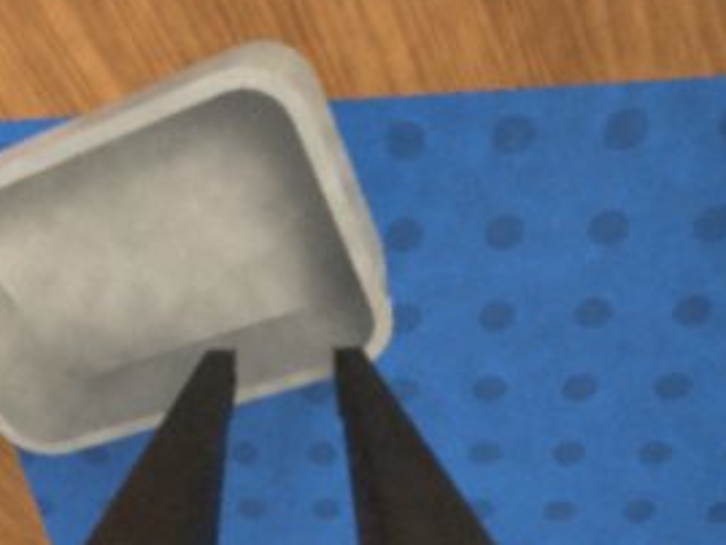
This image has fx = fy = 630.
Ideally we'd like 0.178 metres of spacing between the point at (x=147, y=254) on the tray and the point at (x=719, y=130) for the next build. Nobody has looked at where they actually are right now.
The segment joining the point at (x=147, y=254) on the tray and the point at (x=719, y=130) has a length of 0.151 metres.
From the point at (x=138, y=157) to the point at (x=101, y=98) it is 0.018 metres.
